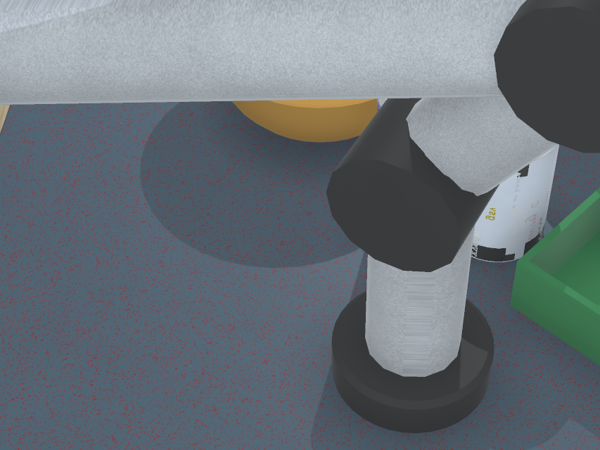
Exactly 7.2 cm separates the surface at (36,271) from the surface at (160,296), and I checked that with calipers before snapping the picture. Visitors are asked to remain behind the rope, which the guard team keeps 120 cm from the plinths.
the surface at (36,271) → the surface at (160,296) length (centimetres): 7.2
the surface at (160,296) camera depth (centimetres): 70.3
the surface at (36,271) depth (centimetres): 71.6
